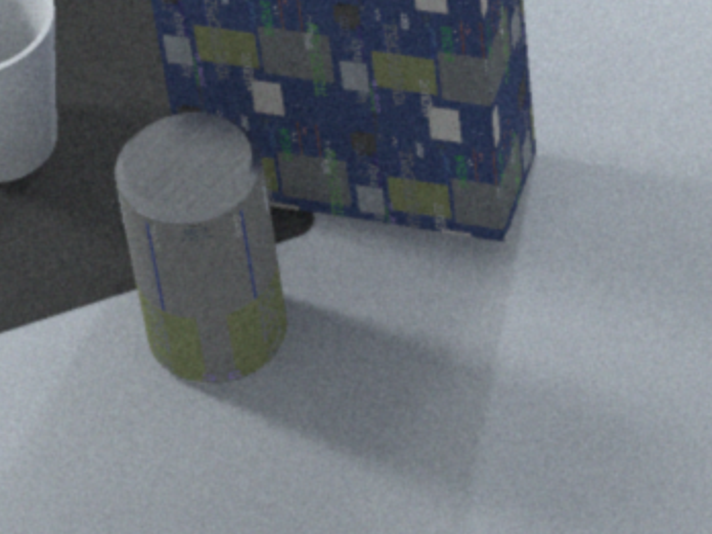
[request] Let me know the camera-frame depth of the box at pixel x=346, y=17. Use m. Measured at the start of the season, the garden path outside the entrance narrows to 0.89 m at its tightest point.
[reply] 1.96 m
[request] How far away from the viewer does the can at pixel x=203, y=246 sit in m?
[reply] 1.93 m
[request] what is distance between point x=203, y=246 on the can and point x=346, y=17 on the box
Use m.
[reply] 0.12 m
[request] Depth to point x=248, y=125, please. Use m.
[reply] 2.04 m
